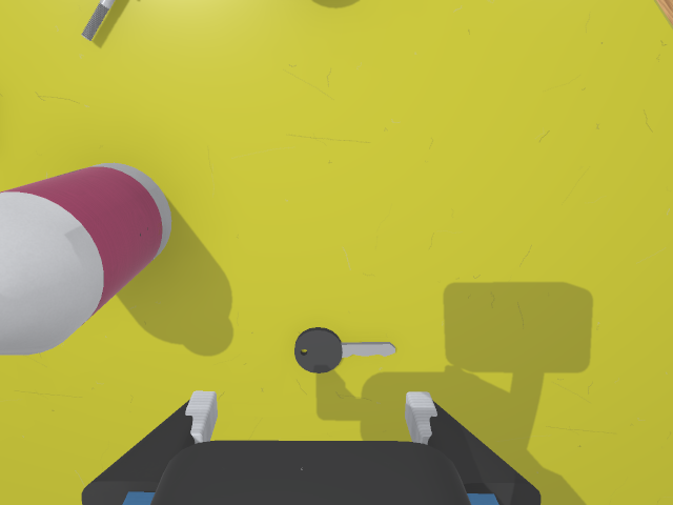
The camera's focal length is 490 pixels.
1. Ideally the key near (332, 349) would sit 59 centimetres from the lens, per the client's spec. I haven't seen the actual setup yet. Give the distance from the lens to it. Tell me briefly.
Along the camera's viewing axis, the key near (332, 349) is 27 centimetres out.
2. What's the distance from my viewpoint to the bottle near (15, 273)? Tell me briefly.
The distance between the lens and the bottle near (15, 273) is 14 centimetres.
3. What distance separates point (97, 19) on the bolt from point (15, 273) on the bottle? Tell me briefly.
Point (97, 19) on the bolt and point (15, 273) on the bottle are 13 centimetres apart.
